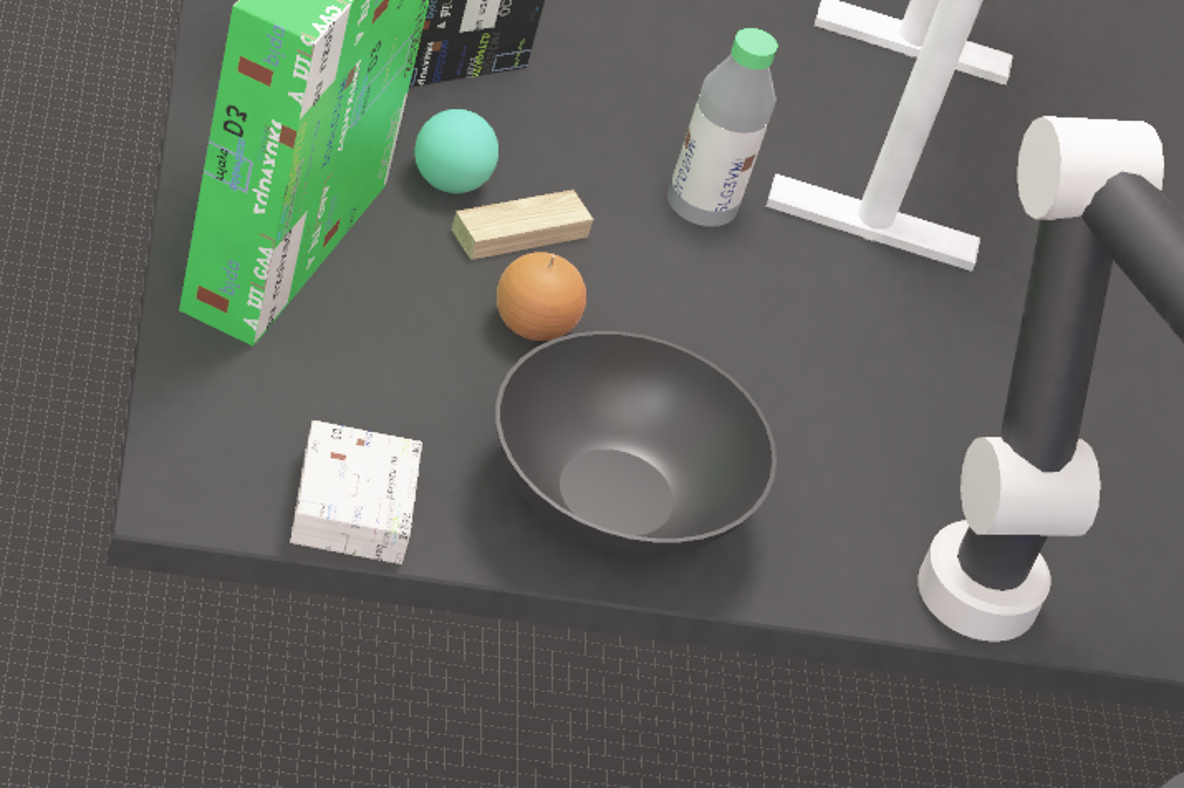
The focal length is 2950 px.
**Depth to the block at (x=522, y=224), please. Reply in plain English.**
2.1m, roughly.

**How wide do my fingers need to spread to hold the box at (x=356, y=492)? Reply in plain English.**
I'd say 0.07m.

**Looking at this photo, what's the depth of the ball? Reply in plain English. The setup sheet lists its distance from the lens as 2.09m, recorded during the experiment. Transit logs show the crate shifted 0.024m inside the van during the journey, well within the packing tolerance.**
2.09m.

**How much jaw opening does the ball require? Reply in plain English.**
0.06m

